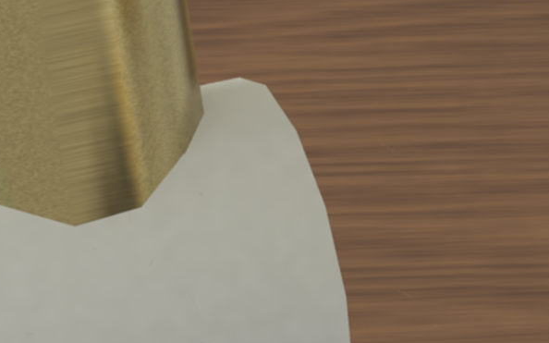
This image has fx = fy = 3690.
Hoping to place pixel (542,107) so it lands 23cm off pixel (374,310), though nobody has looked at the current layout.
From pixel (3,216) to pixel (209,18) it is 188cm.
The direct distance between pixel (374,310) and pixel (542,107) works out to 28cm.
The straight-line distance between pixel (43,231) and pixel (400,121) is 176cm.
